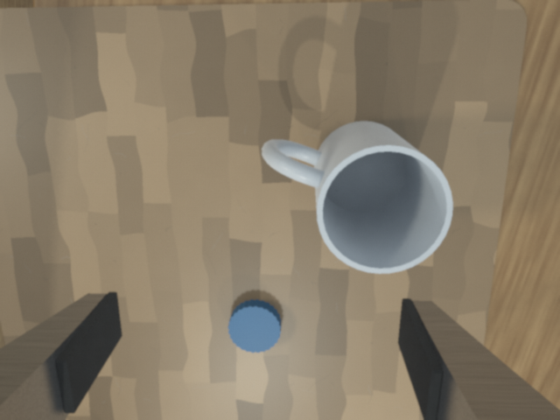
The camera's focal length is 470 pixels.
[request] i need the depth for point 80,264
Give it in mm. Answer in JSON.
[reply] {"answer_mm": 376}
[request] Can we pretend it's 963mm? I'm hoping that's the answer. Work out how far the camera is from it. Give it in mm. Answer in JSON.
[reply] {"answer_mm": 376}
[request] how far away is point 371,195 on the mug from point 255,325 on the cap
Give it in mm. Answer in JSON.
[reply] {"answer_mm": 136}
